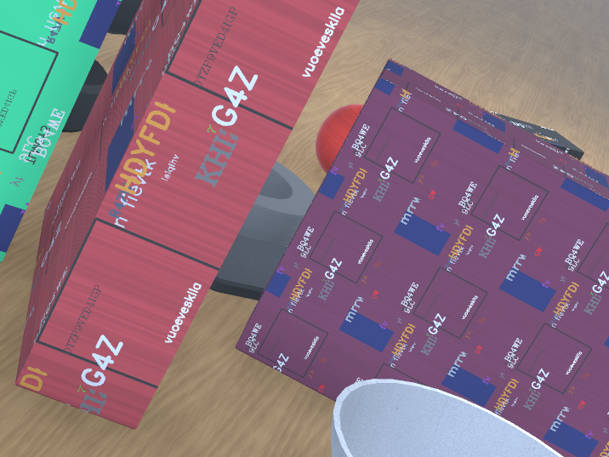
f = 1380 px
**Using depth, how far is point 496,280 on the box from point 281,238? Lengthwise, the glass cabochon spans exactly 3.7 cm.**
about 22.7 cm

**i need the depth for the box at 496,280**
about 68.9 cm

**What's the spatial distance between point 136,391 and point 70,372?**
about 3 cm

